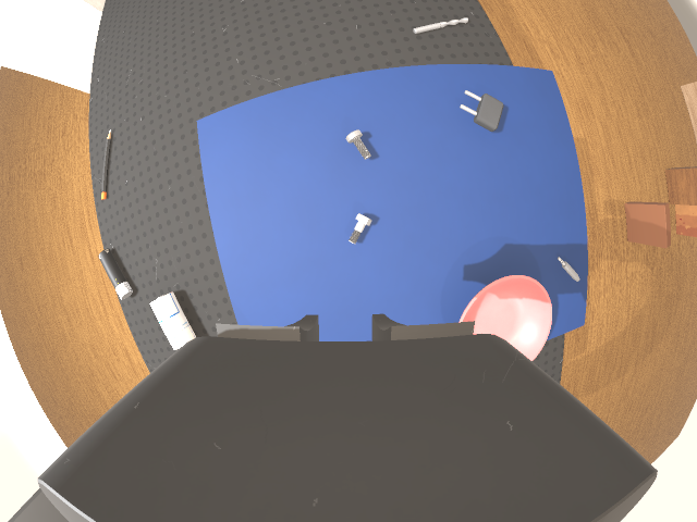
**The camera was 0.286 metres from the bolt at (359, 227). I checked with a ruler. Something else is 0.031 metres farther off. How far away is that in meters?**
0.317

